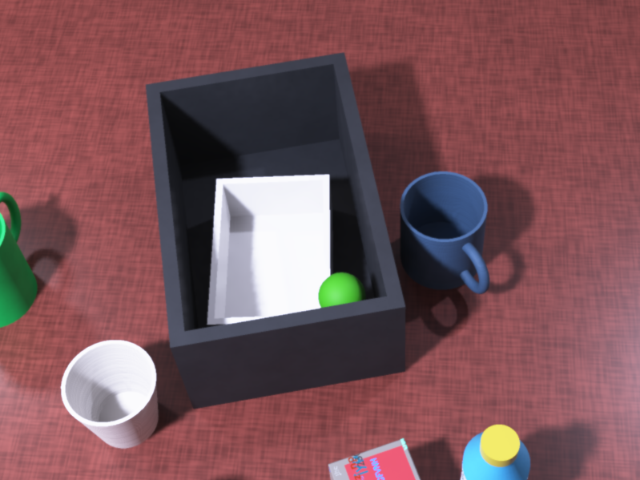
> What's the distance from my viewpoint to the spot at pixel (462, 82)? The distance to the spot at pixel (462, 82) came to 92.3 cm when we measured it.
92.3 cm
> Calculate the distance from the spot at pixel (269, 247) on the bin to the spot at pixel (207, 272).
5.2 cm
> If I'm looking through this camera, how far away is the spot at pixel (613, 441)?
73.2 cm
